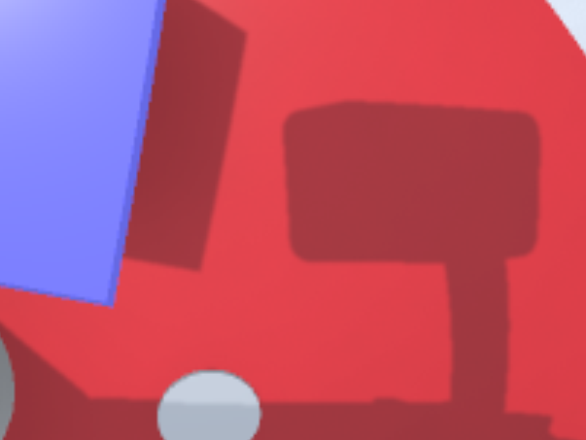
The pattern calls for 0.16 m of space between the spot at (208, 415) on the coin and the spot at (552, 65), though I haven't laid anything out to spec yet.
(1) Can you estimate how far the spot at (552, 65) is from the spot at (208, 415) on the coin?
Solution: 0.118 m
